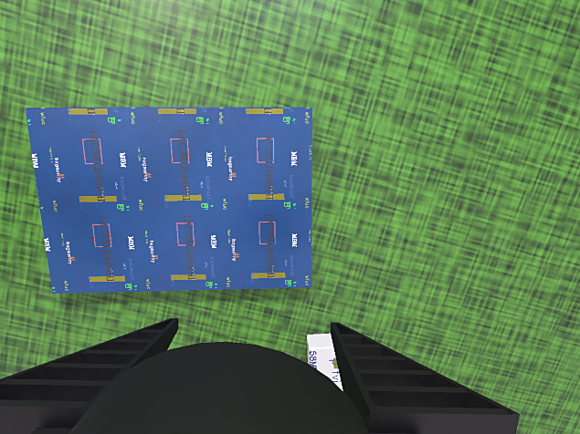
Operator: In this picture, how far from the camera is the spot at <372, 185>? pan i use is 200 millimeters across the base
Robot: Looks like 224 millimeters.
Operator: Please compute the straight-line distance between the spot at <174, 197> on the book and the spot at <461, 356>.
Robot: The distance is about 279 millimeters.
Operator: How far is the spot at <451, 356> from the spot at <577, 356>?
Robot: Approximately 117 millimeters.
